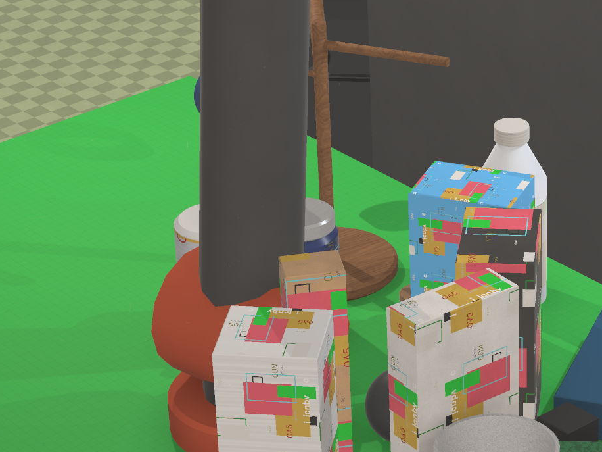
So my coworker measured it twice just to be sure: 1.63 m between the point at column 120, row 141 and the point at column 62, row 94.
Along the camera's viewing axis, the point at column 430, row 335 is 1.54 m out.
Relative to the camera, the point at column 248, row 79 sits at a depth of 1.59 m.
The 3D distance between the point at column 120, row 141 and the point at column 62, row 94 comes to 1.63 m.
